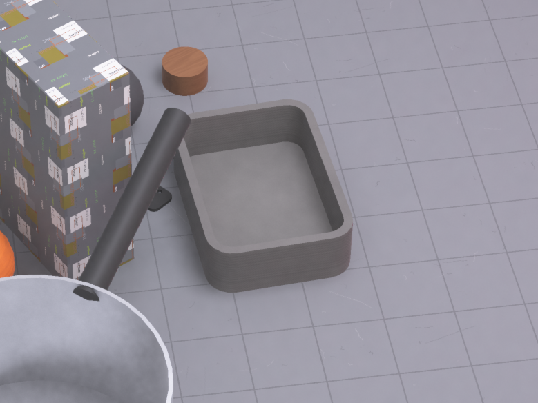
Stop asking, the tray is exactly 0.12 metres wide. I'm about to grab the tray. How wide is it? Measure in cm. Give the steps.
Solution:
Real span = 12.0 cm, as given
There's nothing to calculate: the width is 12.0 cm.
